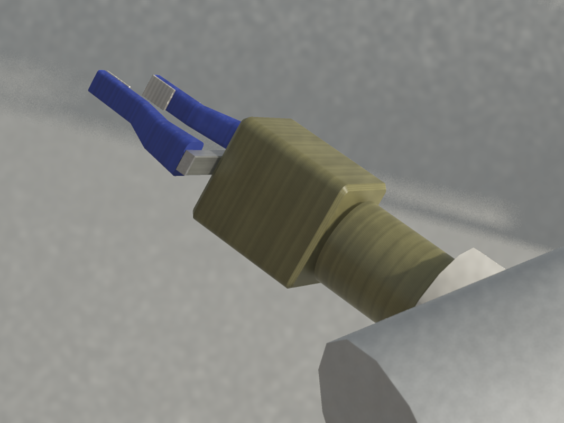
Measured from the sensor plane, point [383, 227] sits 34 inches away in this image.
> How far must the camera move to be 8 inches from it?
That comes to 26 inches.
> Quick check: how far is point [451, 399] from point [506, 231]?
Straight line: 36.1 inches.
